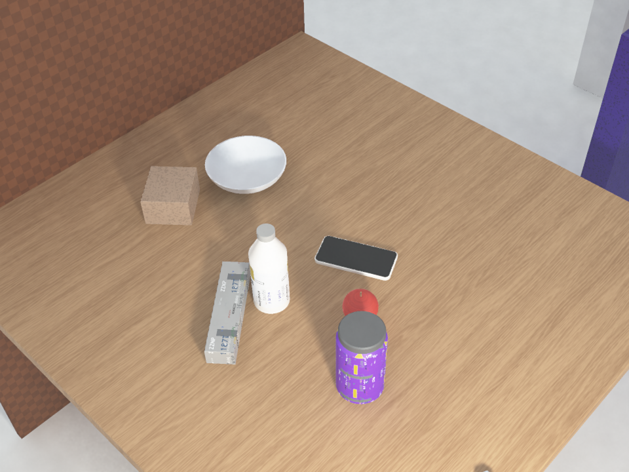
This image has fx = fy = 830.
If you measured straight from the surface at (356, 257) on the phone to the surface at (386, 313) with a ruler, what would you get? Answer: 0.4 ft
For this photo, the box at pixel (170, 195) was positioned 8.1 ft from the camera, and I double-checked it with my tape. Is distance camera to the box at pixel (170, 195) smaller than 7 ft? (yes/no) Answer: no
